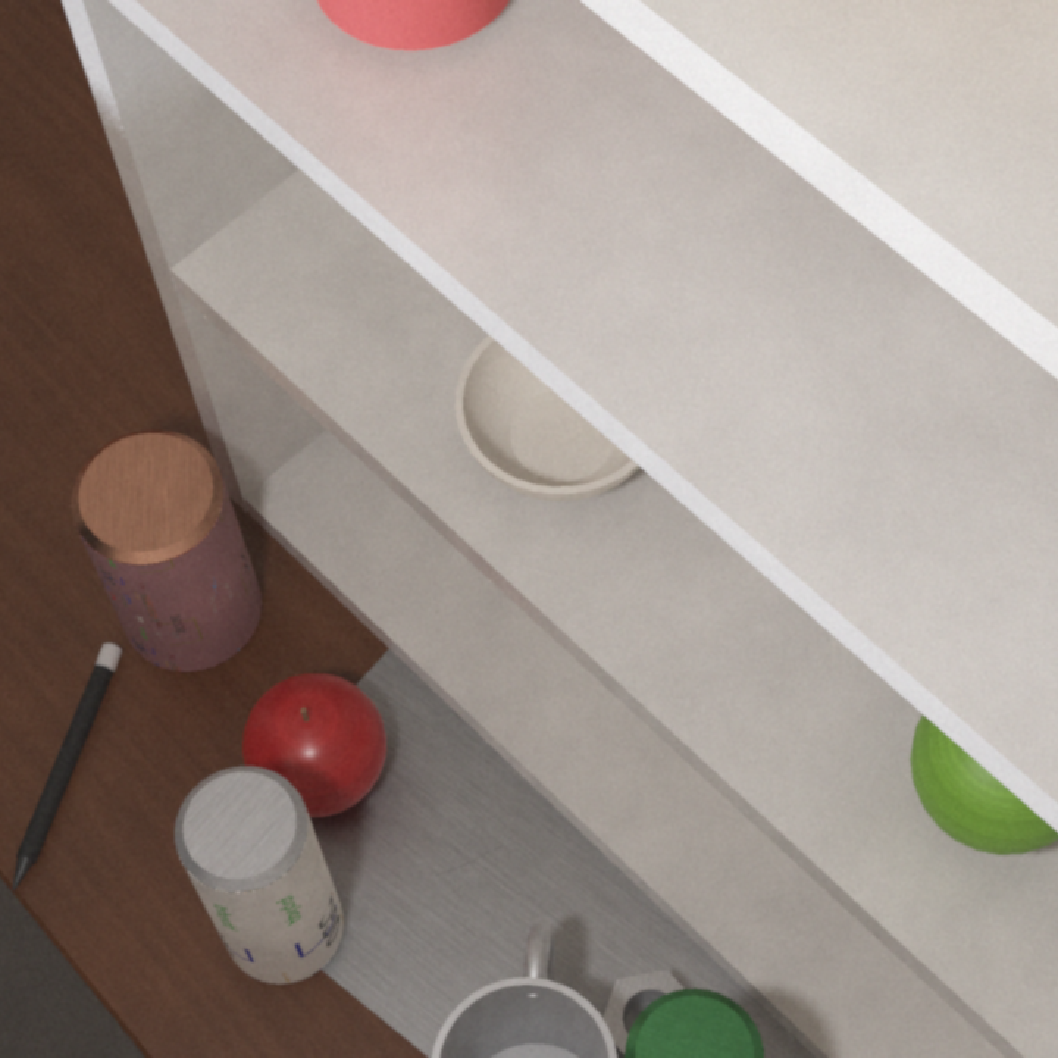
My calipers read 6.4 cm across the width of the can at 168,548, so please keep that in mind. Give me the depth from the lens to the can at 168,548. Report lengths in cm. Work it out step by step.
Physical size = 6.4 cm (given)
Opposite edges: (99, 574), (239, 527)
Size in the image = sqrt((239 - 99)**2 + (574 - 527)**2) = 148 px
Focal length ~ 2390 px
Depth = focal length * physical size / size in the image = 2390 * 6.4 / 148 = 103.4 cm
